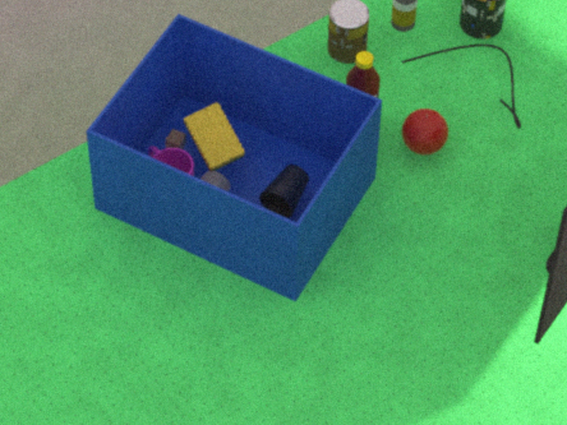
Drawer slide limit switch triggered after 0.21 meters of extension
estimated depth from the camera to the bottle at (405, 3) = 3.47 meters
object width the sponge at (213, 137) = 0.07 meters
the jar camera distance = 3.43 meters
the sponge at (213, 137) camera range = 3.24 meters
